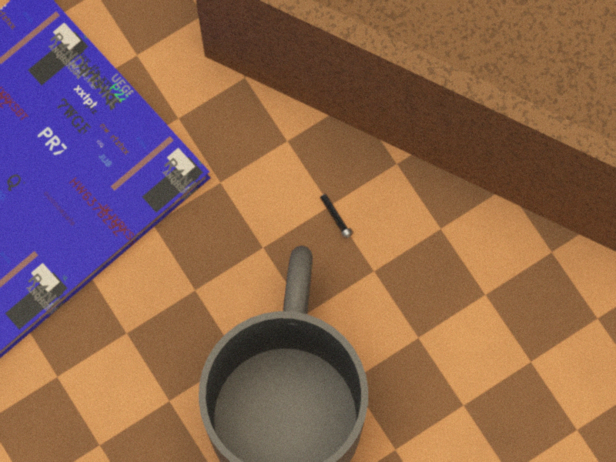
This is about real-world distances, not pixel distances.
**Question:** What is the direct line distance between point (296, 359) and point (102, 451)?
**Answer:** 9.9 cm

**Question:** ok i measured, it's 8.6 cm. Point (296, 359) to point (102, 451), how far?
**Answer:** 8.6 cm

